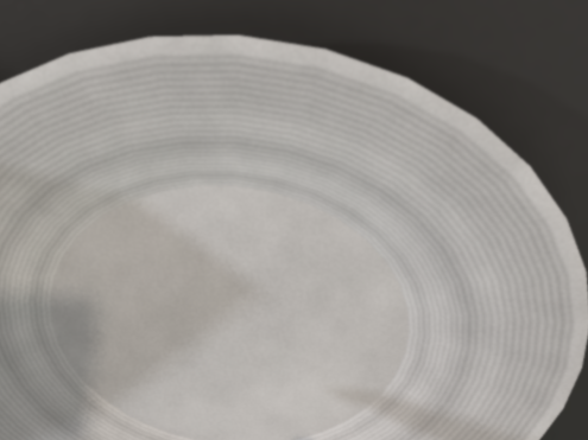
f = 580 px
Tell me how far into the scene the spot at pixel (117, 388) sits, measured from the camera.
Roughly 17.6 cm.
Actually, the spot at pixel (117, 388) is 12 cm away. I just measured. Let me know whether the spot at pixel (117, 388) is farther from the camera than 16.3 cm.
No.
